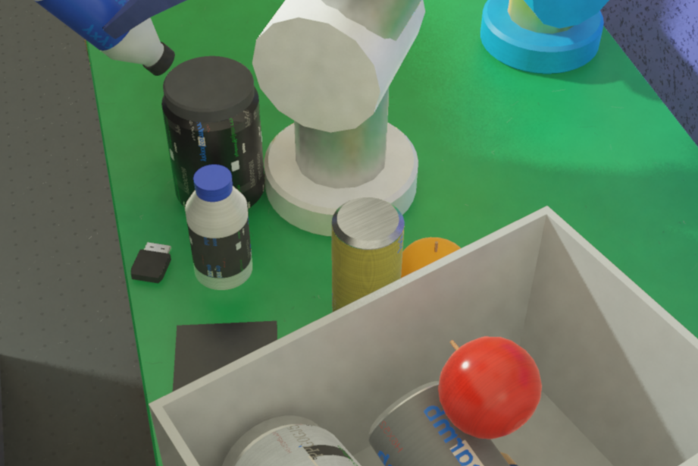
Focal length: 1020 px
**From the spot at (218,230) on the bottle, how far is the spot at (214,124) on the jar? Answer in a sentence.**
A string stretched from the spot at (218,230) on the bottle to the spot at (214,124) on the jar would measure 4 inches.

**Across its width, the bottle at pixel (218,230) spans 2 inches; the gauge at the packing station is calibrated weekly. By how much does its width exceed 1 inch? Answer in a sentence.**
That comes to 1 inch.

